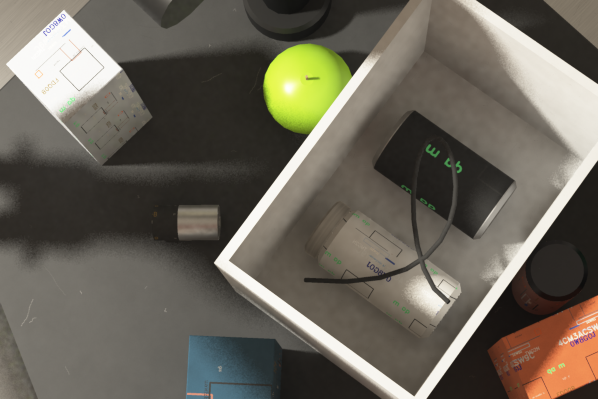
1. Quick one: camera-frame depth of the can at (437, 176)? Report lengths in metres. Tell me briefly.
It's 1.42 metres away.
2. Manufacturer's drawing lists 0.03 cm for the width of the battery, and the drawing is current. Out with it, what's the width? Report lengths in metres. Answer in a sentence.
About 0.03 metres, going by the photo. Is 0.03 cm a typo?
